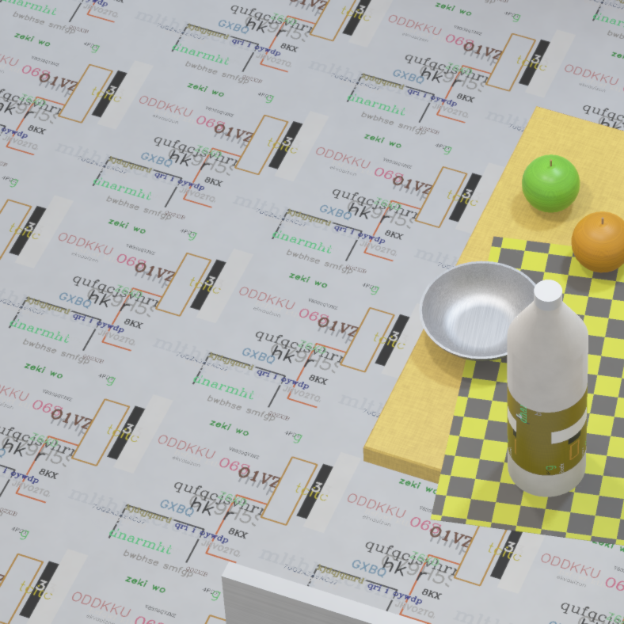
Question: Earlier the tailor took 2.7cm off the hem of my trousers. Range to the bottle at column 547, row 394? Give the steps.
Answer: Physical size ≈ 8.7 cm
Opposite edges: (507, 388), (587, 388)
Size in pixels = 587 - 507 = 80 px
Focal length ≈ 4100 px
Depth = focal length × physical size / size in pixels = 4100 × 8.7 / 80 = 445.9 cm
